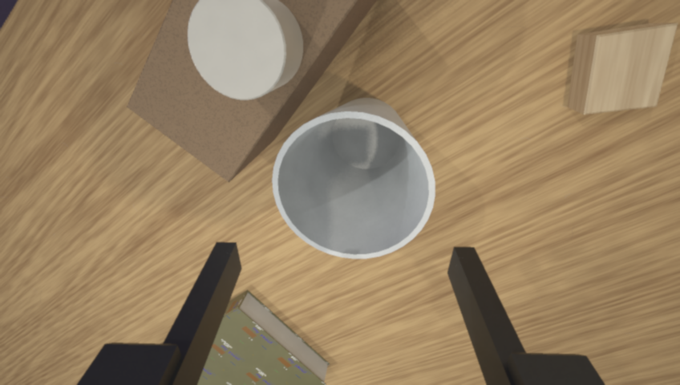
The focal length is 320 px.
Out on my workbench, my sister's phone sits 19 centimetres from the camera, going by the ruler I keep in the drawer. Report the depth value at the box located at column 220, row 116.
17.5 centimetres.
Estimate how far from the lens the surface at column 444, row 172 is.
I'd say 25.8 centimetres.
